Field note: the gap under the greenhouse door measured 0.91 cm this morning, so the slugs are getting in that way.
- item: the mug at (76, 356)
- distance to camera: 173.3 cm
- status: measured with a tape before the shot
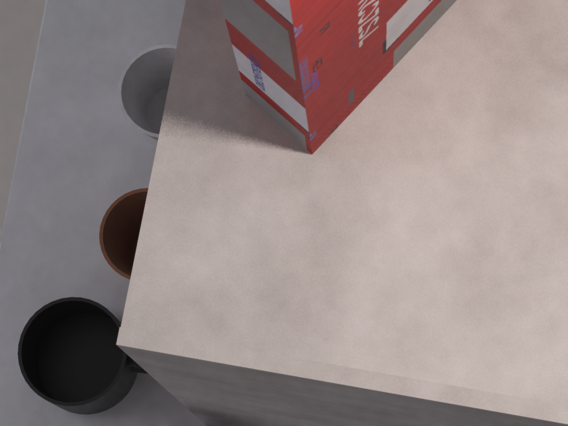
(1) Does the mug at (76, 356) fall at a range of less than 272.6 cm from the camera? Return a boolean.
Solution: true
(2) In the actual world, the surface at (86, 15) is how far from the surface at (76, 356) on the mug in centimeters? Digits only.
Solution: 34
